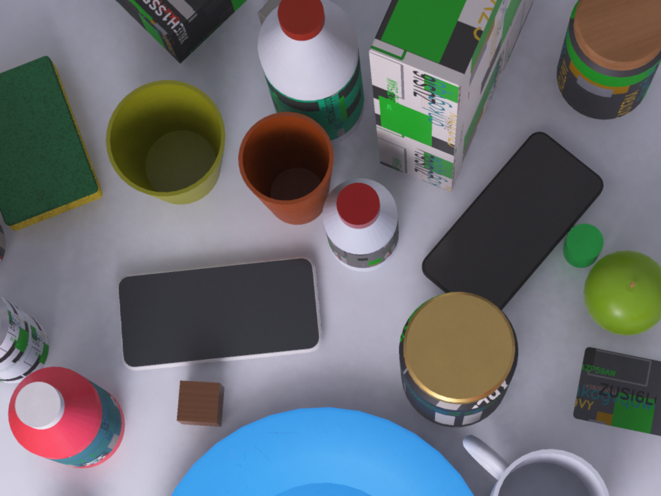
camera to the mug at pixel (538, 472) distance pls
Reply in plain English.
Around 122.8 centimeters.
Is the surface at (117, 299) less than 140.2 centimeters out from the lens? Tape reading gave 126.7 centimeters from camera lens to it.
Yes.
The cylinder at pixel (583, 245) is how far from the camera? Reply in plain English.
The camera is 123 centimeters from the cylinder at pixel (583, 245).
